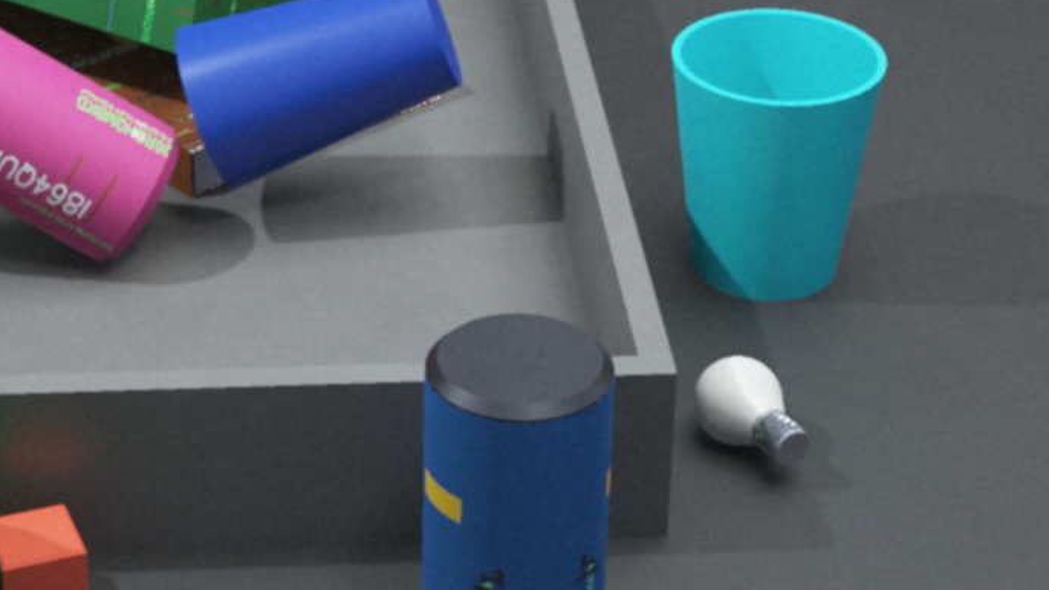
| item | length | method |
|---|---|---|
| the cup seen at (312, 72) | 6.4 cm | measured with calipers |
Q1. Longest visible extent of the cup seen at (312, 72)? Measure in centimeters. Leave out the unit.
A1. 6.4

